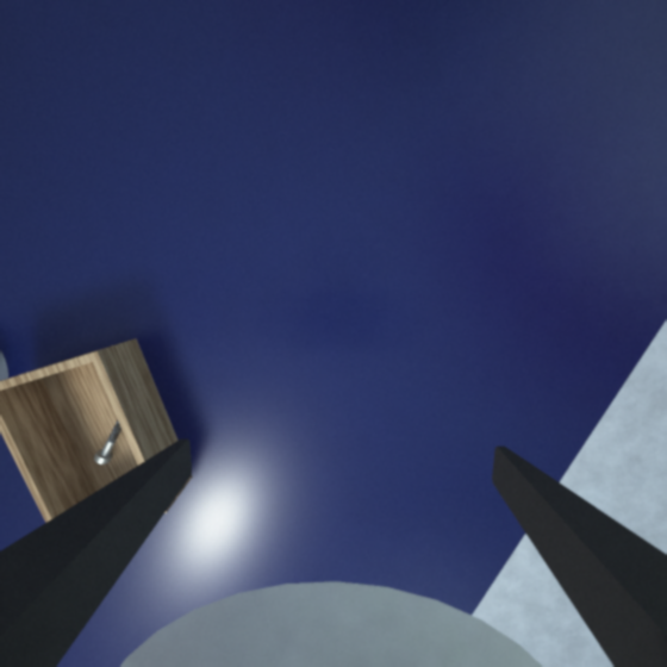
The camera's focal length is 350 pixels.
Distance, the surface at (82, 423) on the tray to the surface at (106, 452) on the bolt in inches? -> Roughly 1.2 in
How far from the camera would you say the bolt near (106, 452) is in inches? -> Roughly 10.4 in
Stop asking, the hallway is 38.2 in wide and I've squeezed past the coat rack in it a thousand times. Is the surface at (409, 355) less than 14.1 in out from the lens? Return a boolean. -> True
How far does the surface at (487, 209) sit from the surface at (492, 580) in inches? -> Roughly 11.5 in
